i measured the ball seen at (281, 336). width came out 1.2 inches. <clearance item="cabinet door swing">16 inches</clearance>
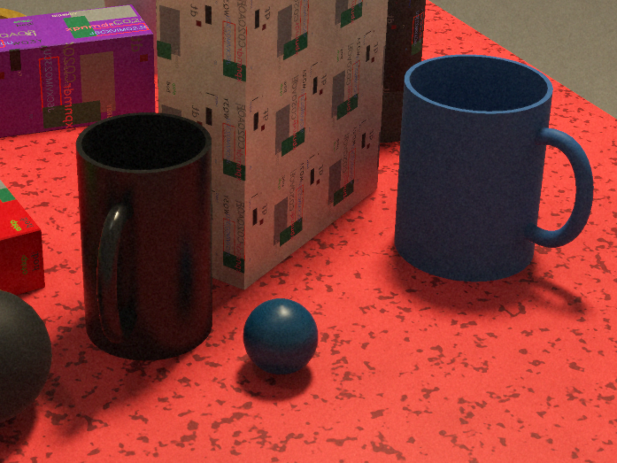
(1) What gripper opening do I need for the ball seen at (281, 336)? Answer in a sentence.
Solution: The answer is 1.2 inches.
